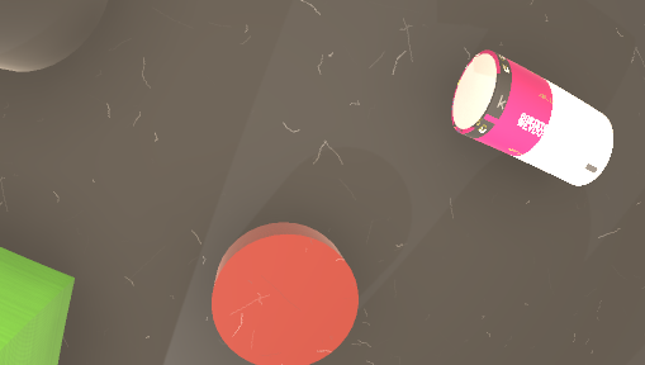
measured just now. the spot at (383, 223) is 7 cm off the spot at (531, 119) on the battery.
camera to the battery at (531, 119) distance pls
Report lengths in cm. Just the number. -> 14.4
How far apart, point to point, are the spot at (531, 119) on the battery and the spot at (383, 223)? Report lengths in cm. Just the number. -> 7
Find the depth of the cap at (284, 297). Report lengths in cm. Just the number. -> 15.2
